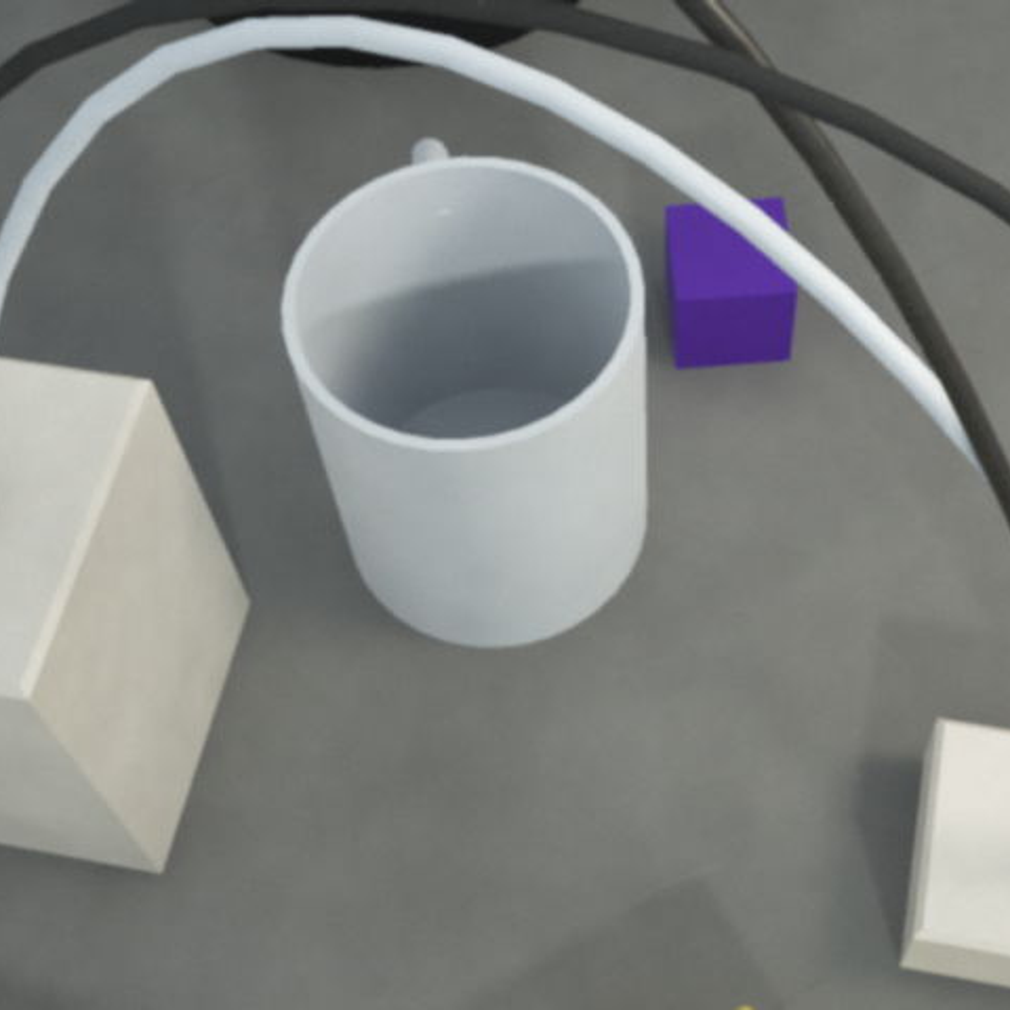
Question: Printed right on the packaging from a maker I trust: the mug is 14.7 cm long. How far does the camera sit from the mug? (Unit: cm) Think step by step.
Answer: Actual size ≈ 14.7 cm (from the question)
Endpoints: (459, 158), (470, 643)
Size in pixels = √((470 − 459)² + (643 − 158)²) = 485 px
Focal length ≈ 1780 px
Distance = focal length × actual size / size in pixels = 1780 × 14.7 / 485 = 54.0 cm
